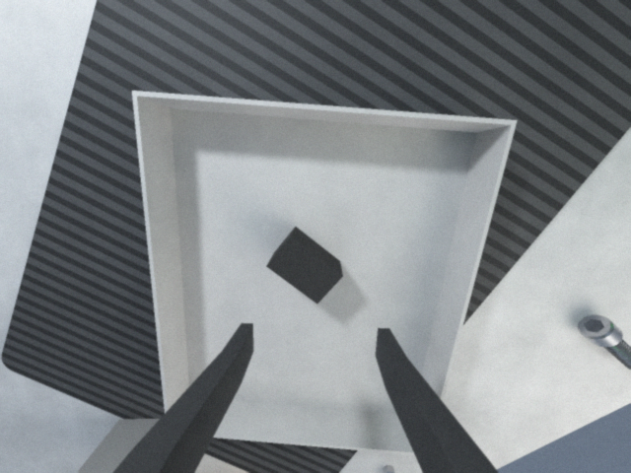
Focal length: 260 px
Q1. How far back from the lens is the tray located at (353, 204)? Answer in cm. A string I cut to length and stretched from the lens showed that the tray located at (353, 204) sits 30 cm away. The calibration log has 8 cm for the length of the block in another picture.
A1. 30

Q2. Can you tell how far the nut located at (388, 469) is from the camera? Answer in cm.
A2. 41.1

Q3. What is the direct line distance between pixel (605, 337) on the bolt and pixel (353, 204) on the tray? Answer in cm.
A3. 34.2

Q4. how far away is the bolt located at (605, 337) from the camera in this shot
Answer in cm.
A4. 30.7

